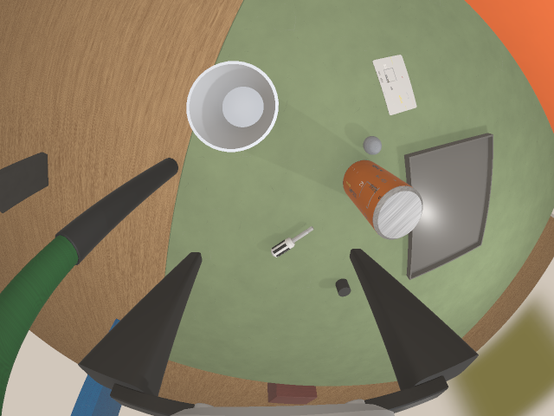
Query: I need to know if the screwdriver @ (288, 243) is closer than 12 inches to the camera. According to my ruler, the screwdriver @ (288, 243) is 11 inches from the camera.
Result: Yes
